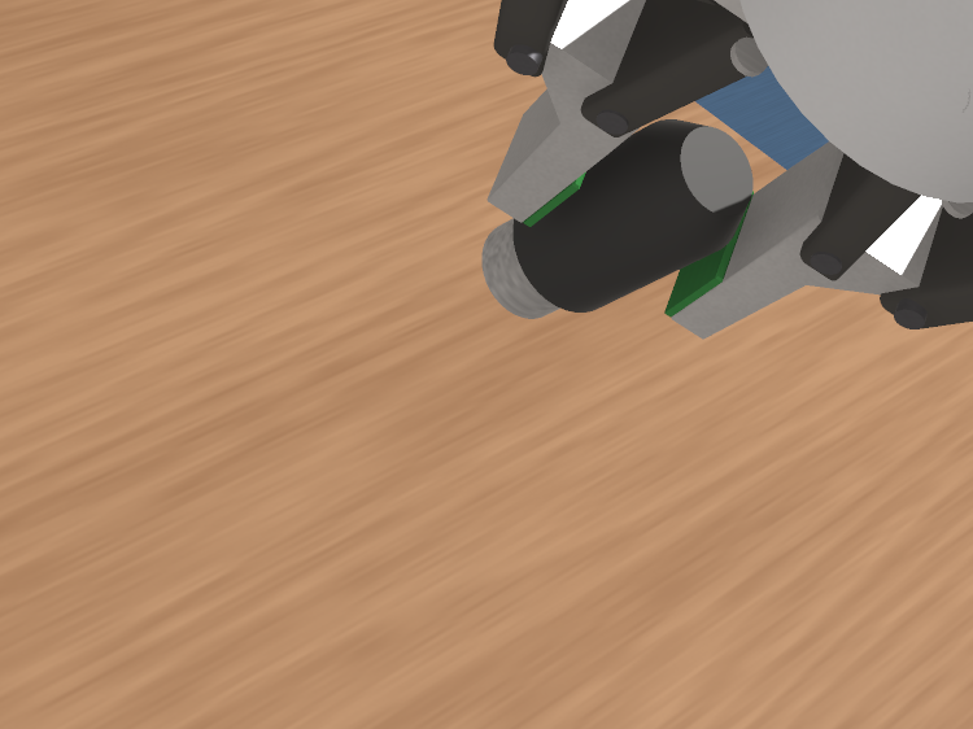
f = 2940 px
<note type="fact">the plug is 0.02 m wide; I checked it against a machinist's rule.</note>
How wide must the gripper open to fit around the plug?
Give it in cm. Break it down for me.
Actual size = 2.0 cm, as given
No estimate is needed, so the answer is 2.0 cm.
